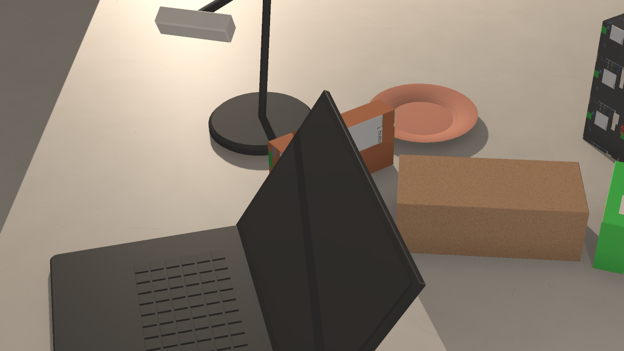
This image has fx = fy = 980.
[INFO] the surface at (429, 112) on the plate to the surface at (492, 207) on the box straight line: 13.5in
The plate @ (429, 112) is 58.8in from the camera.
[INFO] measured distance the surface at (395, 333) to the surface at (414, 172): 8.8in
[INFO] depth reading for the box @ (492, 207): 46.5in
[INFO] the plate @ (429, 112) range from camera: 58.8in
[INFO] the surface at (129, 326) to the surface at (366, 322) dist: 12.3in
